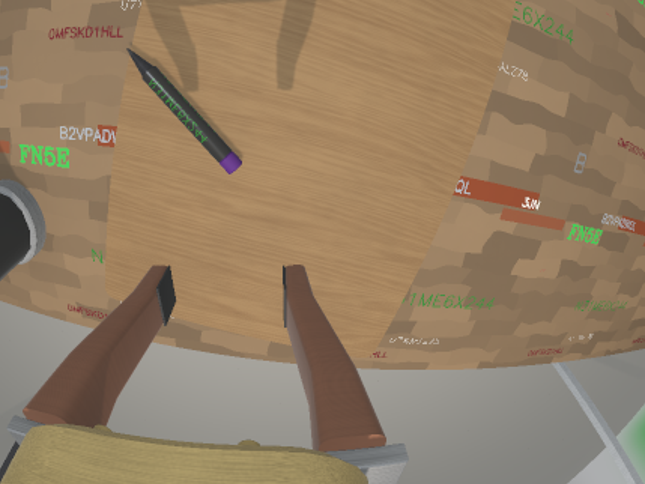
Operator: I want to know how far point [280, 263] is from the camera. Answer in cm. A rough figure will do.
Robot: 32
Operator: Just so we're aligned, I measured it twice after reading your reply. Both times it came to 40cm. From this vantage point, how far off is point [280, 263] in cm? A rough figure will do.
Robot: 40
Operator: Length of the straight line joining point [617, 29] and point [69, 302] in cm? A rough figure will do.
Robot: 83
